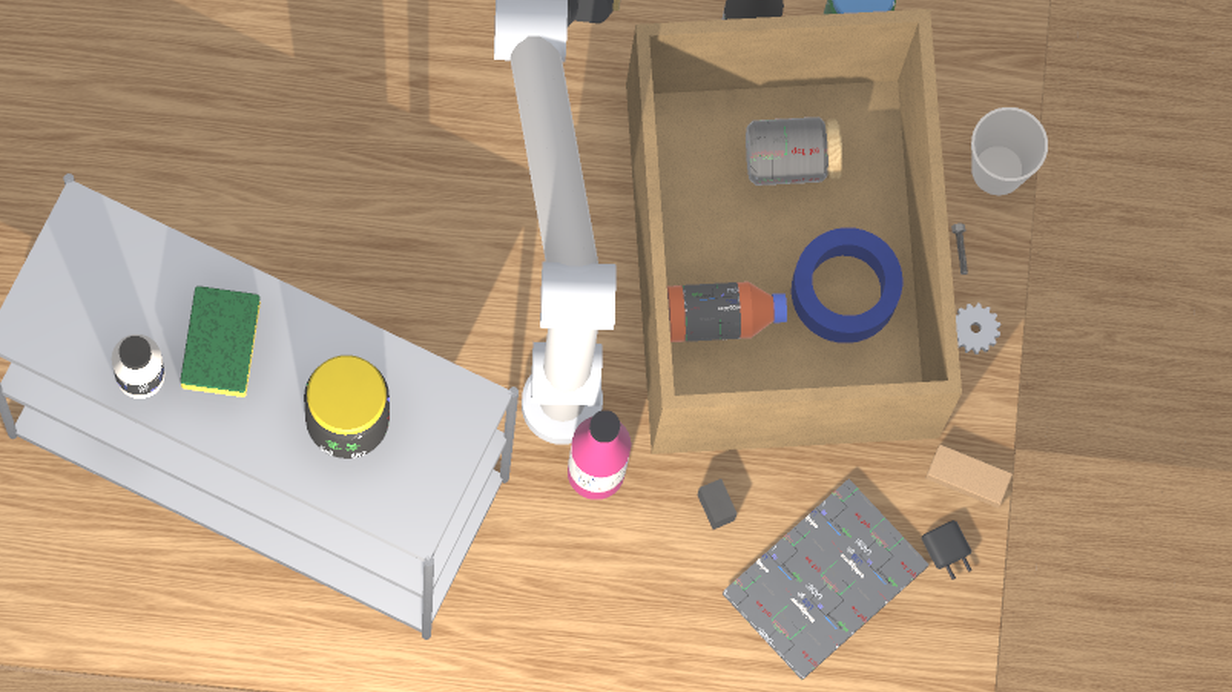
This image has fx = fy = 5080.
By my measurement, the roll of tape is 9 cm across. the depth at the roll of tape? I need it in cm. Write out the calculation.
Actual size ≈ 9.0 cm (as stated)
Endpoints: (797, 268), (896, 301)
Size in the image = √((896 - 797)² + (301 - 268)²) = 104 px
Depth = focal length · actual size / size in the image = 5080 · 9.0 / 104 = 439.6 cm
